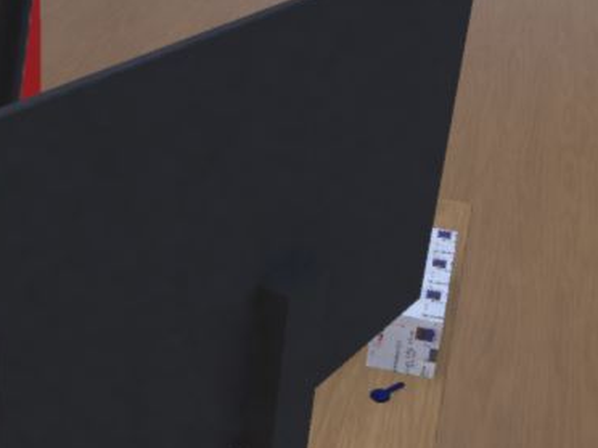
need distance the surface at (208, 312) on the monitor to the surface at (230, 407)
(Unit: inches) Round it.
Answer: 4
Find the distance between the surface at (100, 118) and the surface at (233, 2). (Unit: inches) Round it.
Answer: 175
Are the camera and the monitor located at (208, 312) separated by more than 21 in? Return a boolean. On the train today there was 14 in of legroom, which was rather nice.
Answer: true
